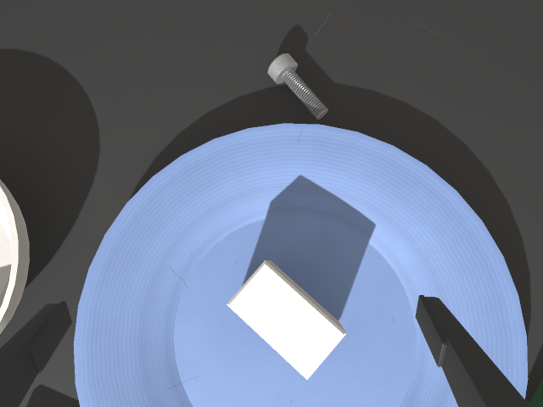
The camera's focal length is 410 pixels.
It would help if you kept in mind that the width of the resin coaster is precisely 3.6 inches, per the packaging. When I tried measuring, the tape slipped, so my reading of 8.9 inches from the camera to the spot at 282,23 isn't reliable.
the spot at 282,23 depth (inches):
9.2
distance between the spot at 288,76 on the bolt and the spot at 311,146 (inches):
1.6
